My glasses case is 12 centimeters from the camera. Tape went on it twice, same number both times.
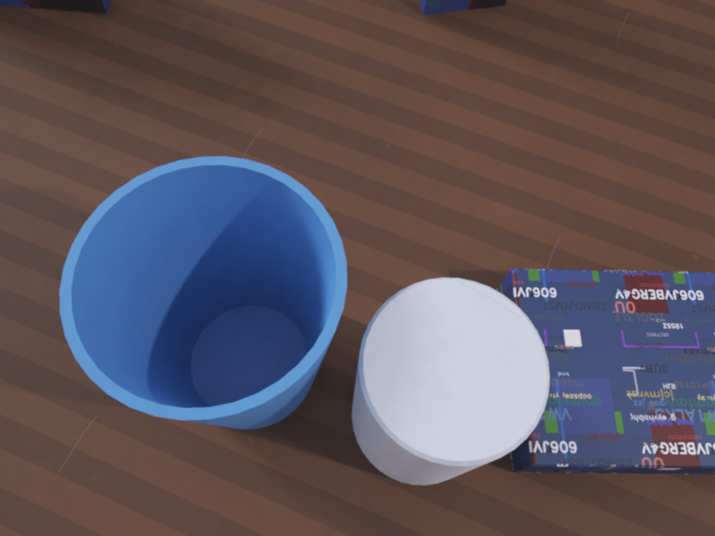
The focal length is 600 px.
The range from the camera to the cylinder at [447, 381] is 17 centimeters.
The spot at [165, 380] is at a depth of 21 centimeters.
